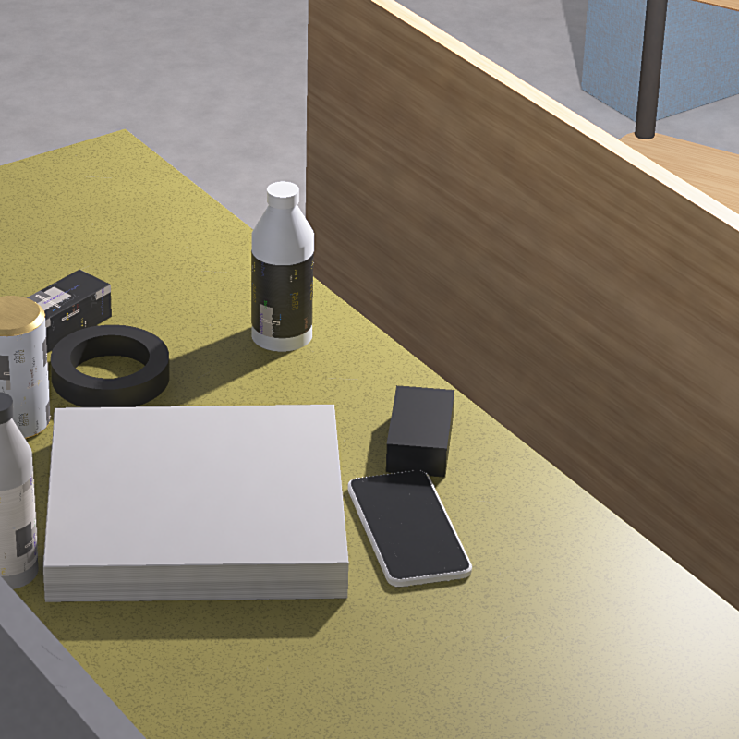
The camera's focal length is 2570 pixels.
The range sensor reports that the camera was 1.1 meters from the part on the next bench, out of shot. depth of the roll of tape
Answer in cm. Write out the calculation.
True size: about 11.1 cm
Endpoints: (51, 365), (168, 365)
Size in the image = 168 - 51 = 117 px
Depth = focal length * true size / size in the image = 2570 * 11.1 / 117 = 243.8 cm
